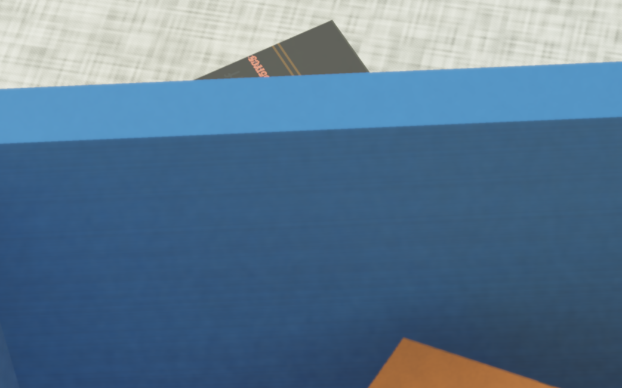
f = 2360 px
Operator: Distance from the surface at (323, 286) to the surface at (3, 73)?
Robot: The 3D distance between the surface at (3, 73) and the surface at (323, 286) comes to 22 cm.
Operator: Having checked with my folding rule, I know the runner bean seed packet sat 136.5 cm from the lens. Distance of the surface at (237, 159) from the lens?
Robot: The distance from the camera to the surface at (237, 159) is 41.9 cm.
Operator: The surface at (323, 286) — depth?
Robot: The camera is separated from the surface at (323, 286) by 45.1 cm.
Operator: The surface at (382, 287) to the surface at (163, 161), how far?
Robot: A string stretched from the surface at (382, 287) to the surface at (163, 161) would measure 5.7 cm.
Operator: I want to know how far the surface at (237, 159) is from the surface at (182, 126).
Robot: The vector from the surface at (237, 159) to the surface at (182, 126) has a length of 1.2 cm.
